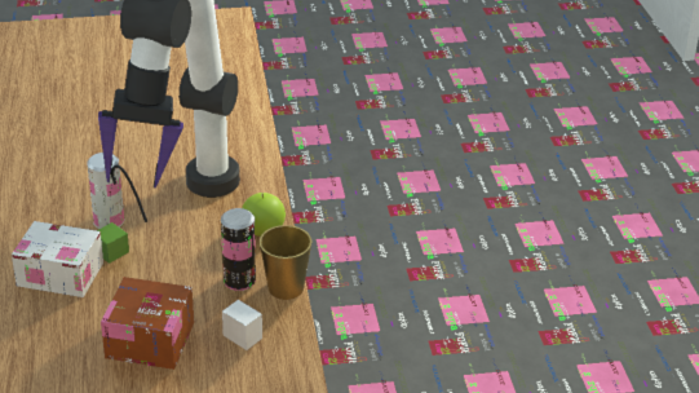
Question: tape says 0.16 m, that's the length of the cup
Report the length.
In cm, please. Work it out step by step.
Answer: Physical size ≈ 16.0 cm (given)
No estimate is needed, so the answer is 16.0 cm.
